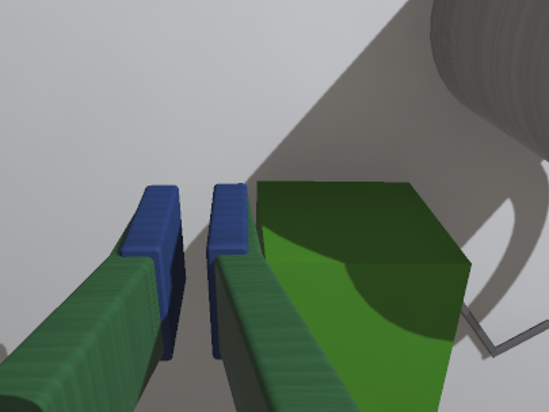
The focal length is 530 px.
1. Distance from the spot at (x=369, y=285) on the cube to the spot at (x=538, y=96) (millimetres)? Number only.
67
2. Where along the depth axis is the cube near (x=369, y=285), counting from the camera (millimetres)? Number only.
157
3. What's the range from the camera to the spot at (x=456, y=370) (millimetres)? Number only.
255
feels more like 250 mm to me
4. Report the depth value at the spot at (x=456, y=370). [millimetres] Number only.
255
